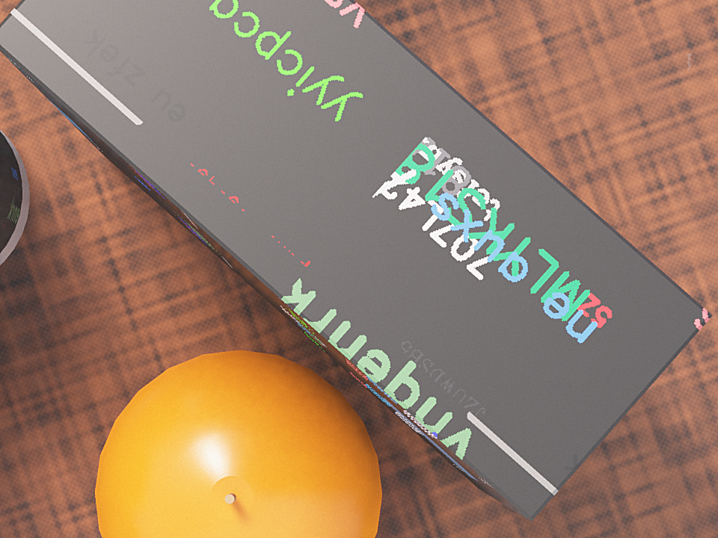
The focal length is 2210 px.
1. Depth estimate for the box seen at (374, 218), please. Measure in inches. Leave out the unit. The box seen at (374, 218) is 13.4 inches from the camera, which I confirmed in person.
13.4
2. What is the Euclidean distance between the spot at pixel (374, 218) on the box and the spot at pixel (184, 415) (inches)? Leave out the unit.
4.6
